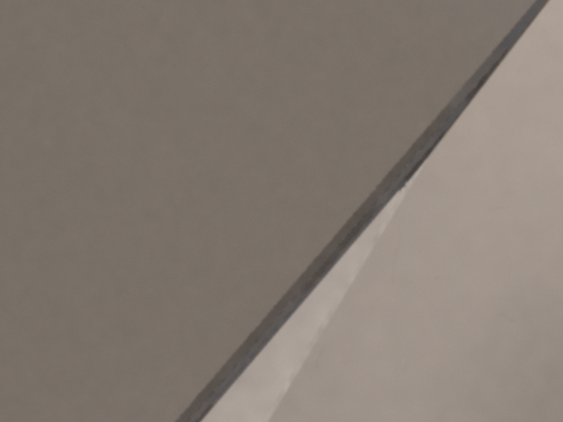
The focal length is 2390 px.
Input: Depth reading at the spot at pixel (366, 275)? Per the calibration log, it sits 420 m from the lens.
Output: I think there's been a mix-up: it looks like 1.614 m, not 420 m.
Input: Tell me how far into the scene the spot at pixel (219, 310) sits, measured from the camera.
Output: Maybe 0.508 m.
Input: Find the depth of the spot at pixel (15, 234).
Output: The depth is 0.508 m.
